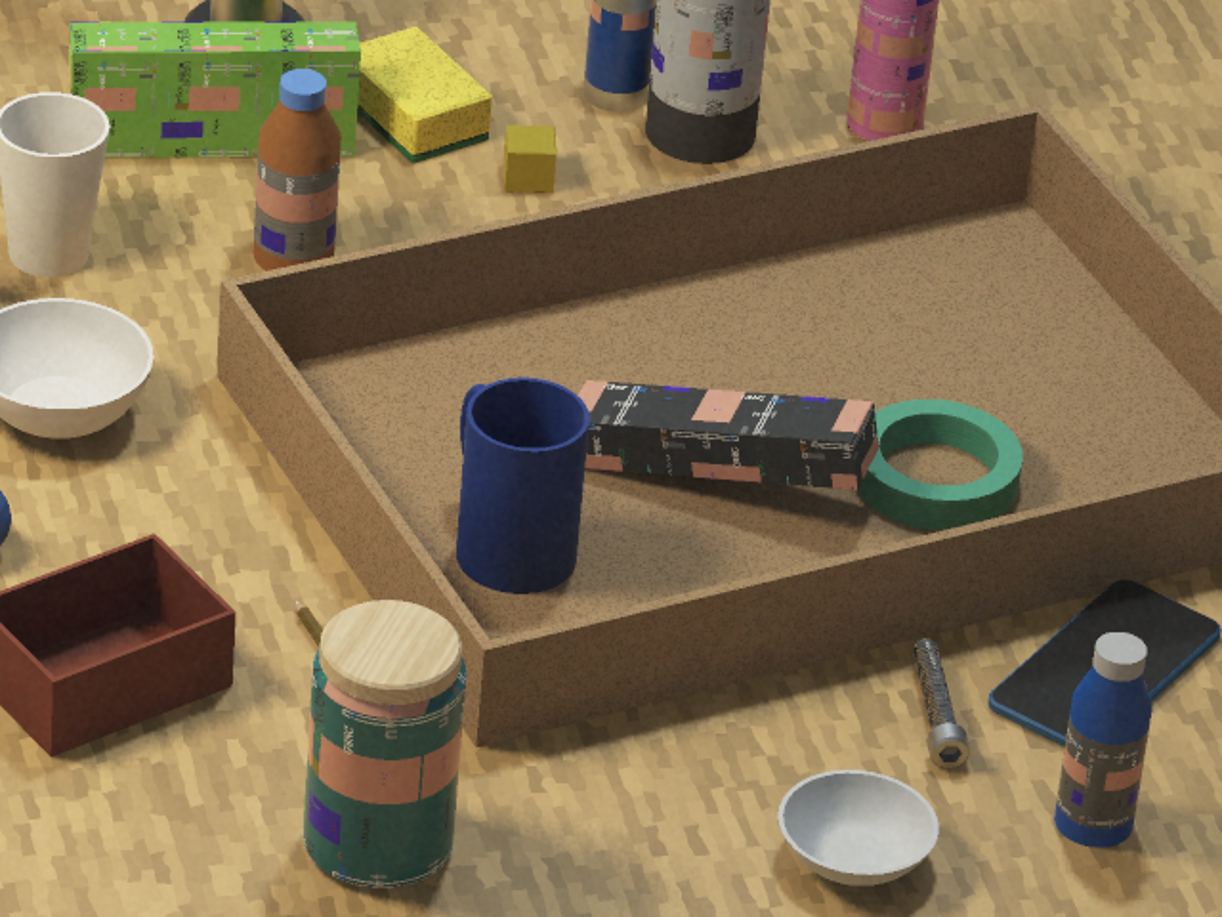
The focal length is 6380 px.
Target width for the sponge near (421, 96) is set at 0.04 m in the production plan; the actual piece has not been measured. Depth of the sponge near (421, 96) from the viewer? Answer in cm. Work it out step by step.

Real size: about 7.4 cm
Edge pixels: (383, 134), (454, 59)
Apparent size = sqrt((454 - 383)^2 + (134 - 59)^2) = 103 px
Depth = focal length * real size / apparent size = 6380 * 7.4 / 103 = 458.4 cm
